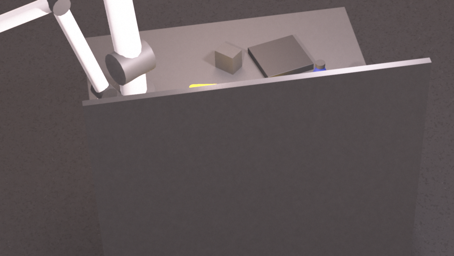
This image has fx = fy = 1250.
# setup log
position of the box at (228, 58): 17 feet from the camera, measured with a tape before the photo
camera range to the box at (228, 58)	17 feet.
